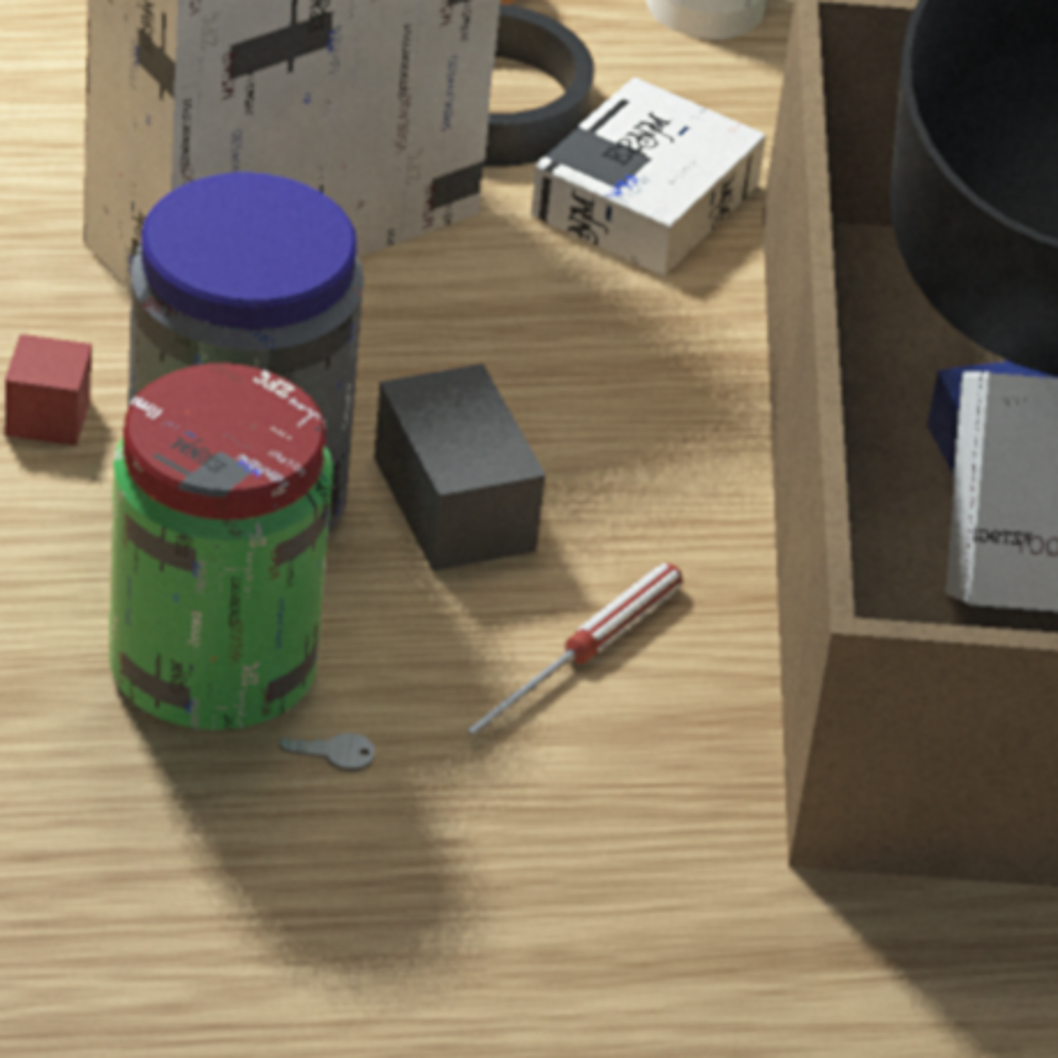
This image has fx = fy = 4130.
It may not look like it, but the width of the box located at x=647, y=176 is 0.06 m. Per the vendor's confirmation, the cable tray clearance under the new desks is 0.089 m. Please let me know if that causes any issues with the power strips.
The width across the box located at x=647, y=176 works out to 0.06 m.
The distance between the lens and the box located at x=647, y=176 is 1.38 m.
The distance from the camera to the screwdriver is 1.23 m.
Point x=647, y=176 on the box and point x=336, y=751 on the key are 0.28 m apart.
